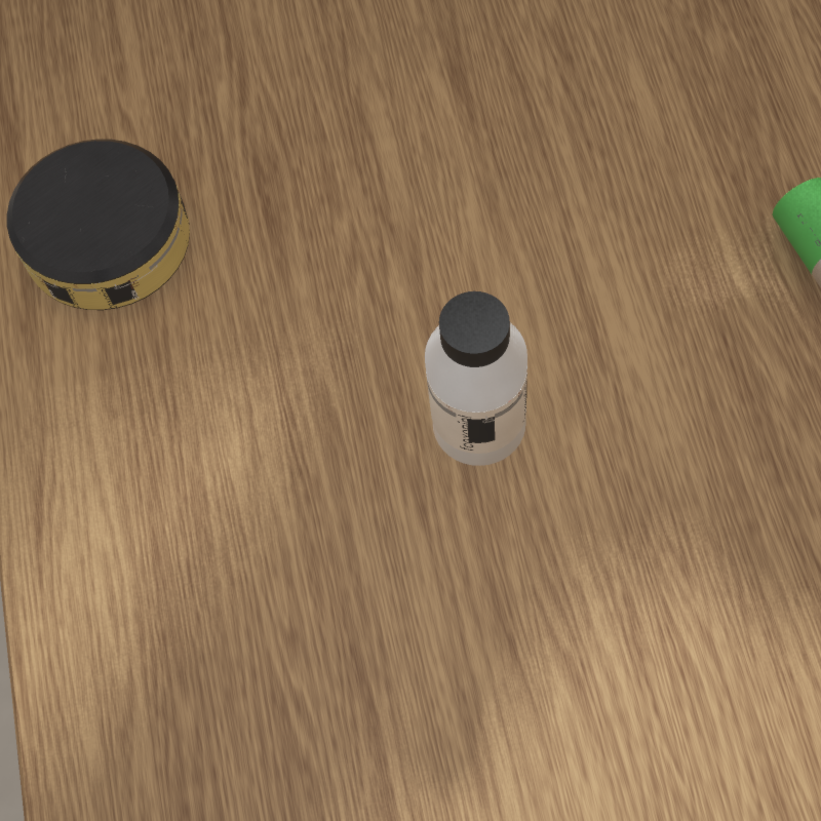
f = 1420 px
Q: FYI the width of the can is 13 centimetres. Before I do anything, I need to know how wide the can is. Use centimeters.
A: 13 centimetres.
